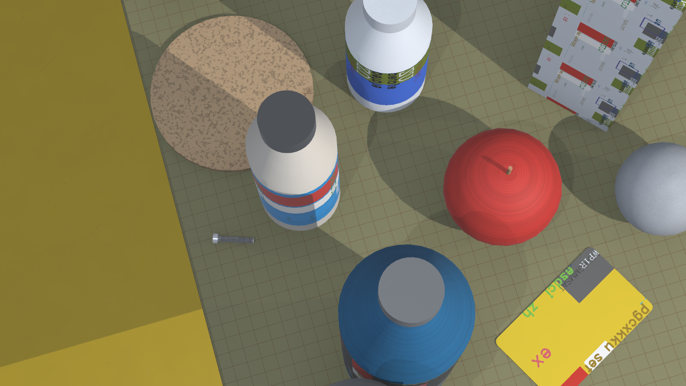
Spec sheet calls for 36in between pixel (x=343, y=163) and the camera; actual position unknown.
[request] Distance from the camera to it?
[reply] Roughly 31in.
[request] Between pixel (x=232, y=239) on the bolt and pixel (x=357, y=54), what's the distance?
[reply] Roughly 5.7in.
